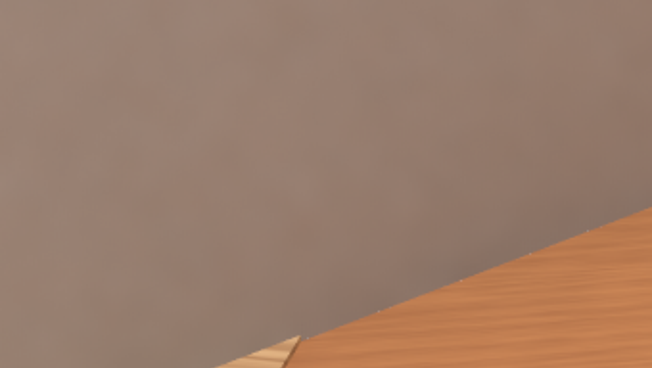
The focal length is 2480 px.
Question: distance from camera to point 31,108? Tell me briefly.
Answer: Its depth is about 46 centimeters.

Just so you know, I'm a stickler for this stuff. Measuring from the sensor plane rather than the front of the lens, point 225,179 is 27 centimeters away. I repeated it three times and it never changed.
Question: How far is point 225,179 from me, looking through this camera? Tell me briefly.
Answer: It's 27 centimeters.

